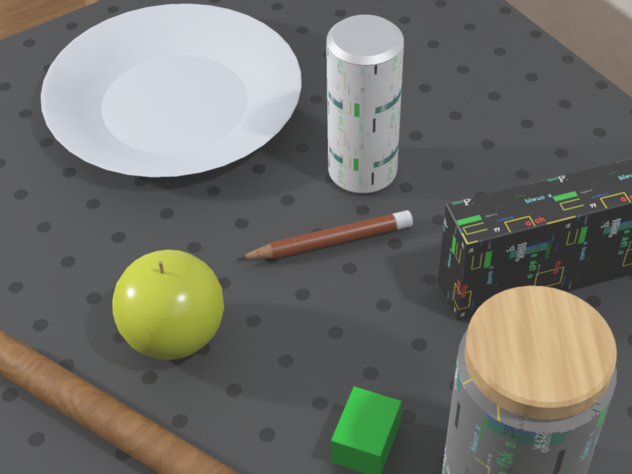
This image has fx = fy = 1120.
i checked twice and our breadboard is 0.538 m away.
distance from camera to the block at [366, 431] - 0.683 m
